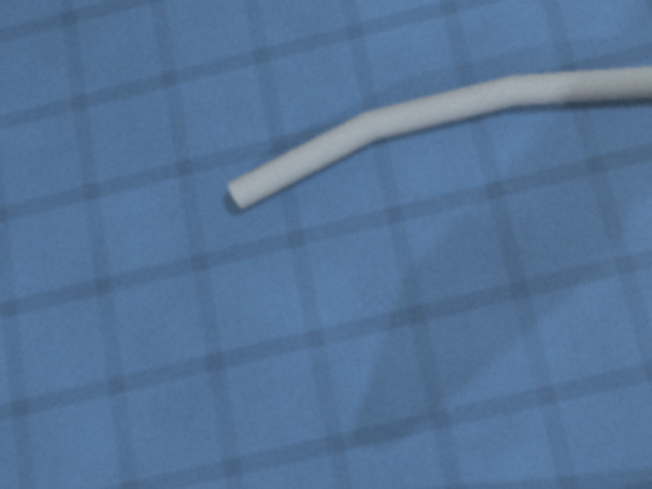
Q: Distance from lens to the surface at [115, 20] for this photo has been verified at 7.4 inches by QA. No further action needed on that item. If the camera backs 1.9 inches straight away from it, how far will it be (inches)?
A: 9.3
